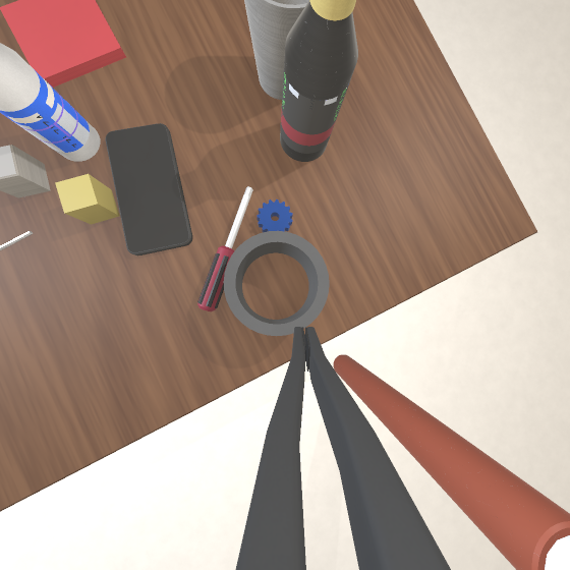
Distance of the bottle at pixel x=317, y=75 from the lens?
Somewhere near 16.4 centimeters.
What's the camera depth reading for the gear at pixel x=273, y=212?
Close to 24.4 centimeters.
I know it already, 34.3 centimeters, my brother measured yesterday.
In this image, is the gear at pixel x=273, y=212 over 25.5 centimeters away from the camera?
Yes
